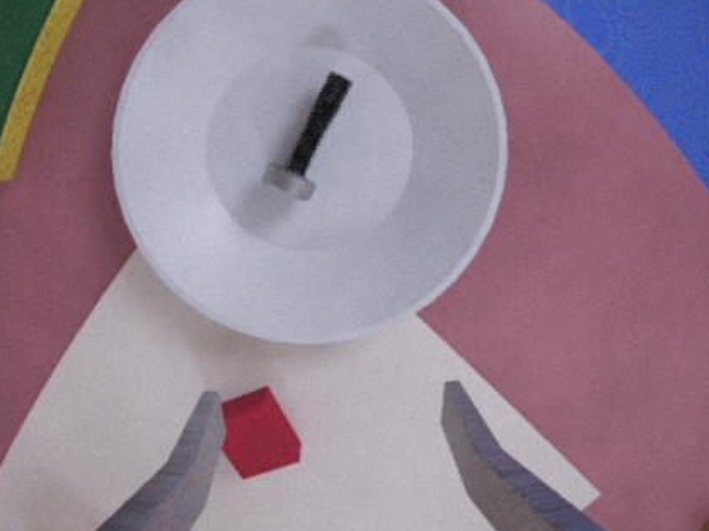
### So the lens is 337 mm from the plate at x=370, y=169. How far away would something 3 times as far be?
1011 mm

